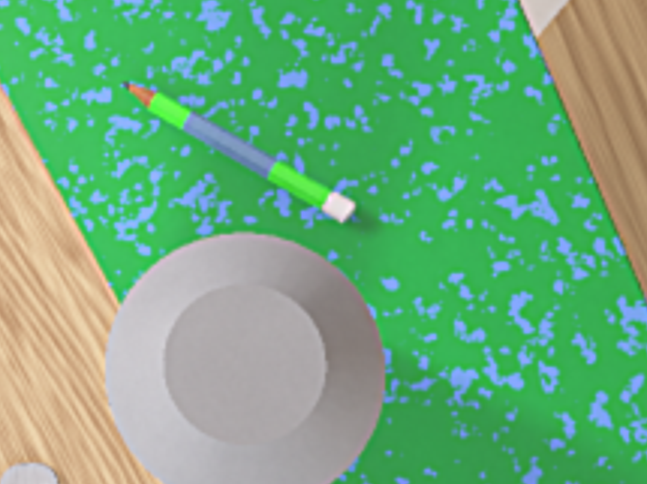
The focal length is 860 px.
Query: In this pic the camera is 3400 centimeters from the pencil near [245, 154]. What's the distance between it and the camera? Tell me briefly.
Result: About 31.5 centimeters, going by the photo. Is 3400 centimeters a typo?
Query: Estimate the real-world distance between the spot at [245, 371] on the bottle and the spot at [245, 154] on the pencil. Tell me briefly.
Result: 16.5 centimeters or so.
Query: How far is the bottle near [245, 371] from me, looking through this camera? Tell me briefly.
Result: Looks like 16 centimeters.
